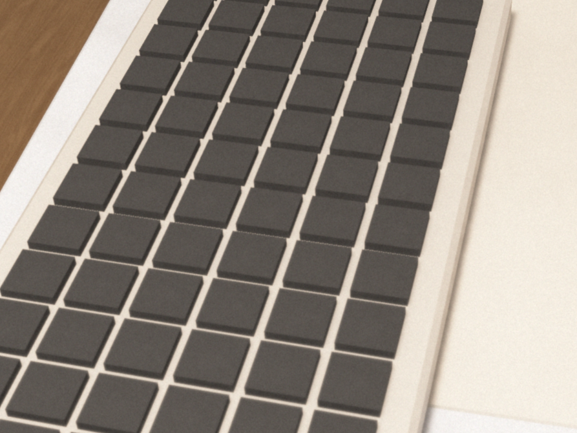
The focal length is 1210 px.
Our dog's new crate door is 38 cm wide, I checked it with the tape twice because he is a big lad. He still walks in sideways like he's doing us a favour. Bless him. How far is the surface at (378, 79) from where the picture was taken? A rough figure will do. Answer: 40 cm
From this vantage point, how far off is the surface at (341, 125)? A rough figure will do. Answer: 38 cm
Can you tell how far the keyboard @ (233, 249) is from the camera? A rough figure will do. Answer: 34 cm
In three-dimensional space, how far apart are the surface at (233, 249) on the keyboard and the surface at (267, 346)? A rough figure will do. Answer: 4 cm
